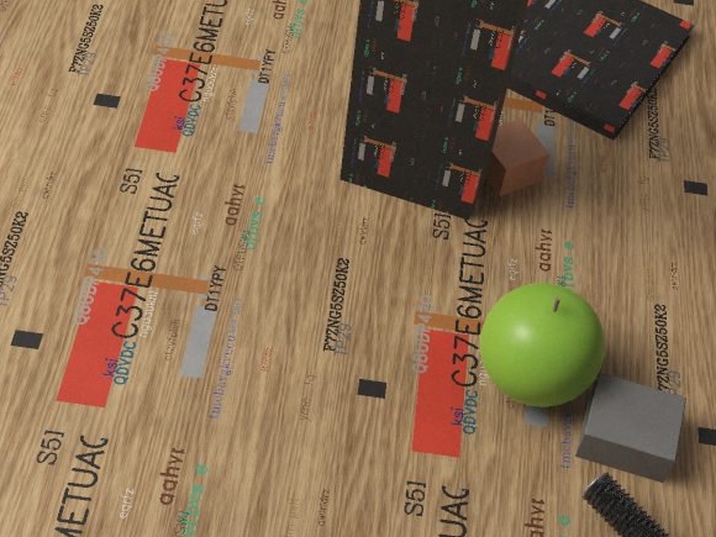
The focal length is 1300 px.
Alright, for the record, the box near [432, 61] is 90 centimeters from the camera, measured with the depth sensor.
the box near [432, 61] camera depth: 90 centimeters.
